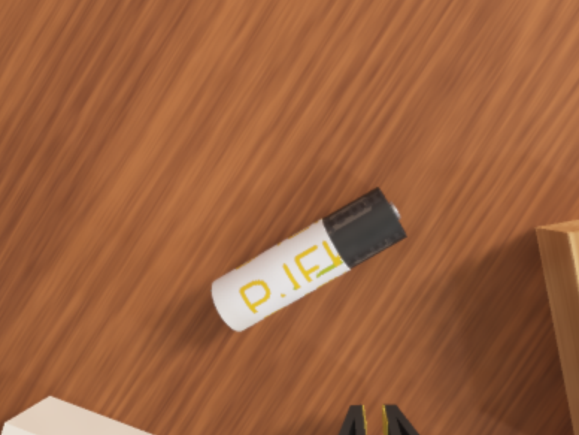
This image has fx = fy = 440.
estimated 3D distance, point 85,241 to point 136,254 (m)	0.022
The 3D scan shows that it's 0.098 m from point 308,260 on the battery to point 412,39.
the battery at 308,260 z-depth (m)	0.161
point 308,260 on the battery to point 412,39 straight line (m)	0.098
